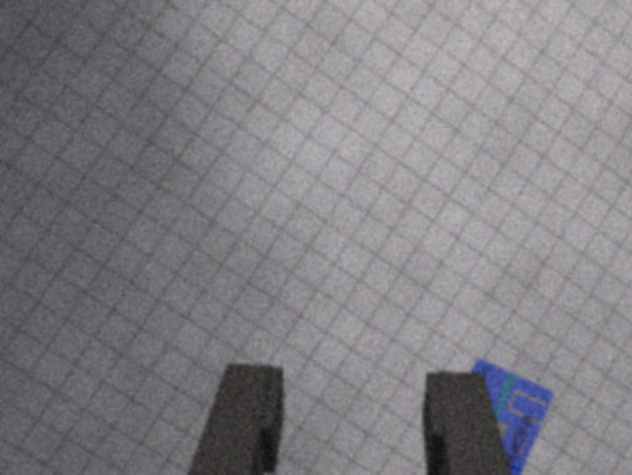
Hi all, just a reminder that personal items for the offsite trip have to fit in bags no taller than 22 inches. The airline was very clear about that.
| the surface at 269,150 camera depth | 15 inches. |
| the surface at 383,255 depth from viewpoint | 16 inches. |
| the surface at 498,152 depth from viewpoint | 16 inches. |
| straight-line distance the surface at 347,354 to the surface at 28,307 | 7 inches. |
